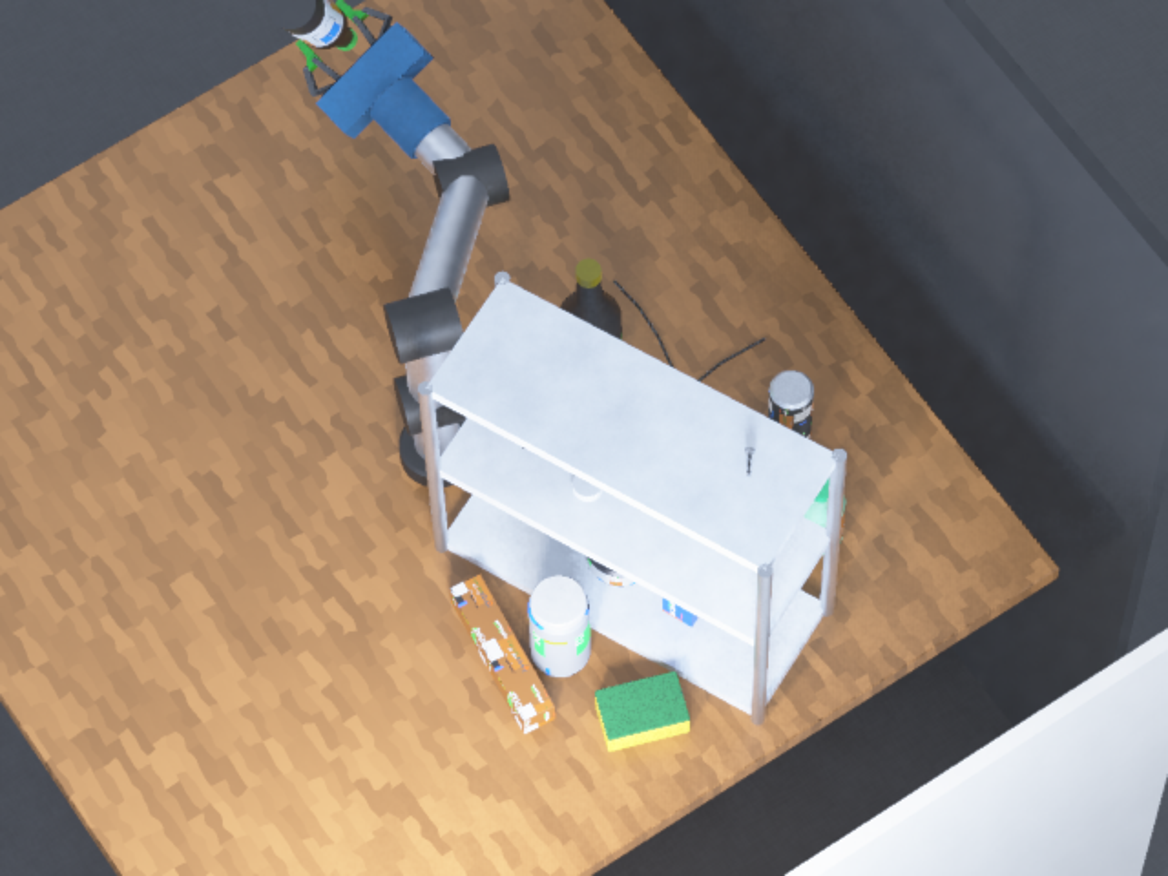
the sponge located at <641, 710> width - 0.1 meters
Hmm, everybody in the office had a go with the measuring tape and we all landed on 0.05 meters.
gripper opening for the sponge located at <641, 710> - 0.05 meters
